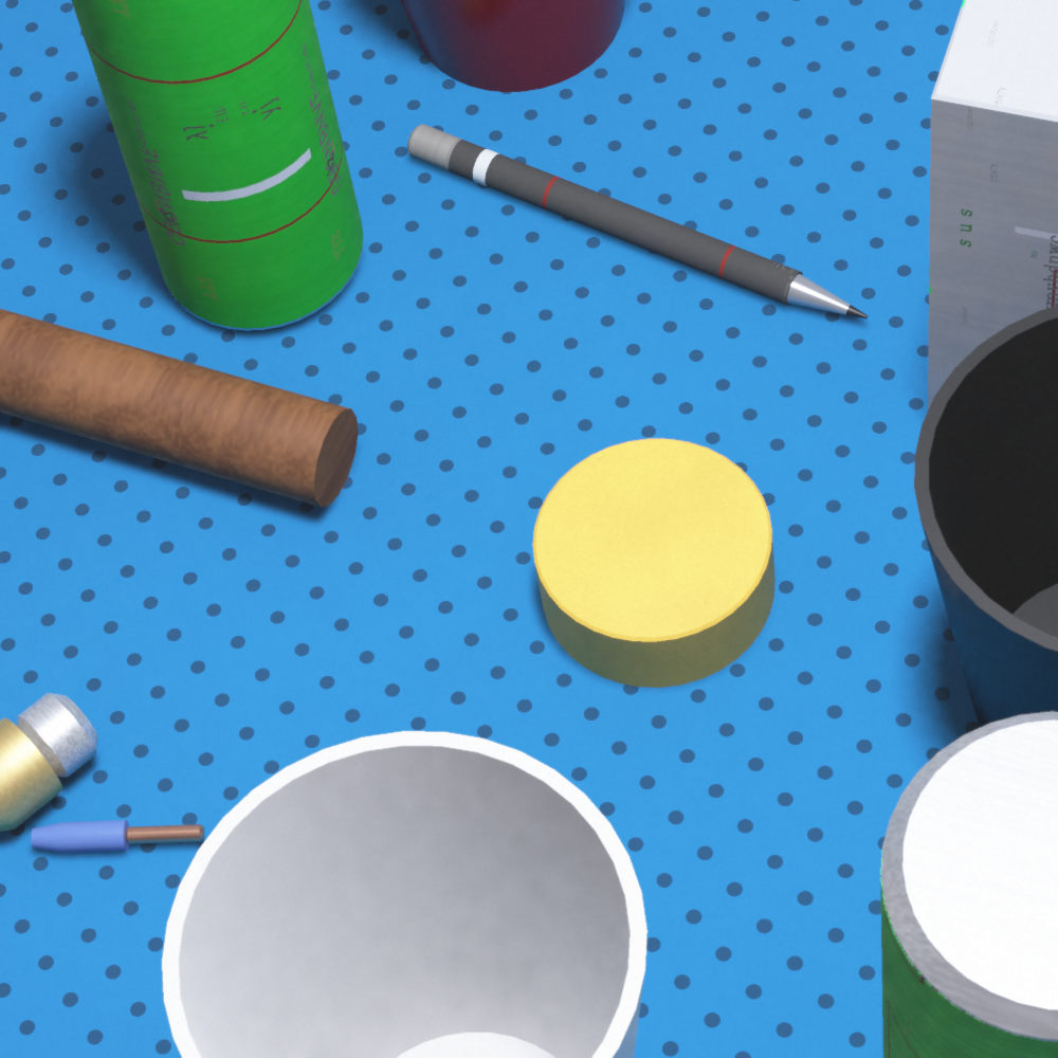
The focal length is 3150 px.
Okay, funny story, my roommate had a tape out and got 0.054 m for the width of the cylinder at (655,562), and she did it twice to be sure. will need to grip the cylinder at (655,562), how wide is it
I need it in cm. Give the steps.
True size = 5.4 cm (given)
Answer: 5.4 cm
